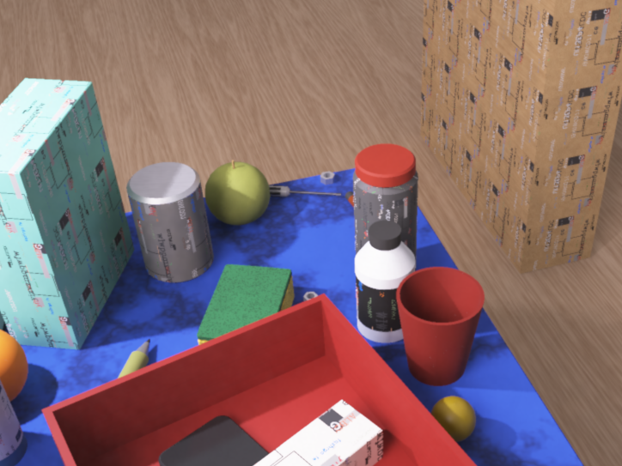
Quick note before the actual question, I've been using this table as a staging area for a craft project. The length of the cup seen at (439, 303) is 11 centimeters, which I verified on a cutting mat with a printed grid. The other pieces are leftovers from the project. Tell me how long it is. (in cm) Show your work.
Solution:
Actual span = 11.0 cm (your figure)
So the length is 11.0 cm.
